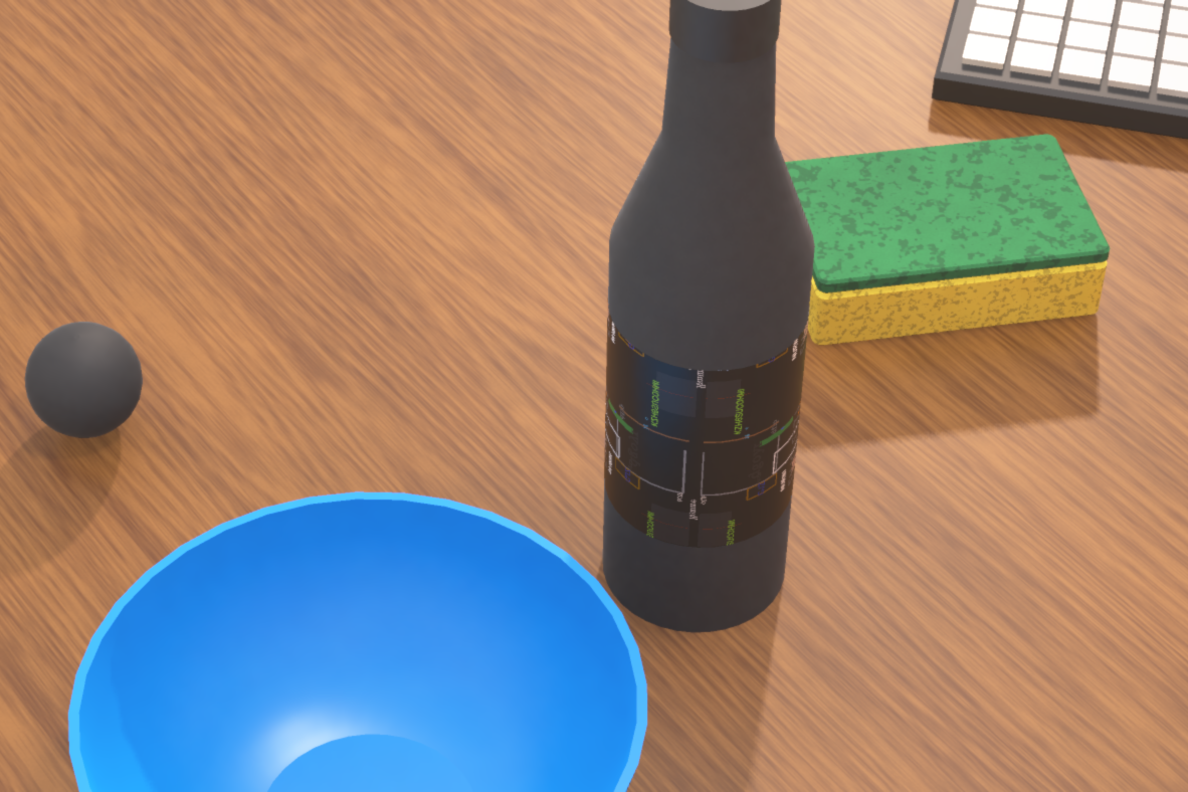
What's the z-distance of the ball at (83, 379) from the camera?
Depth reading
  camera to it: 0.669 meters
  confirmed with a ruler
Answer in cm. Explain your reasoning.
Depth = 66.9 cm (as stated)
So the depth is 66.9 cm.
